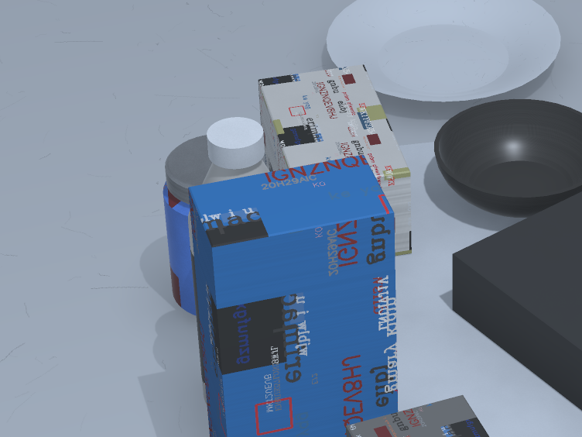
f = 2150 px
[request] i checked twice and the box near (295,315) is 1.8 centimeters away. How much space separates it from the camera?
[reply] Roughly 110.4 centimeters. The 1.8 centimeters figure must have the wrong number or unit.
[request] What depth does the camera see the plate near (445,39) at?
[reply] 153.6 centimeters.
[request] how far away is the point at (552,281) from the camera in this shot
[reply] 123.9 centimeters.
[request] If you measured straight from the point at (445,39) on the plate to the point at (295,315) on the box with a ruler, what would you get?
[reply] 47.9 centimeters.
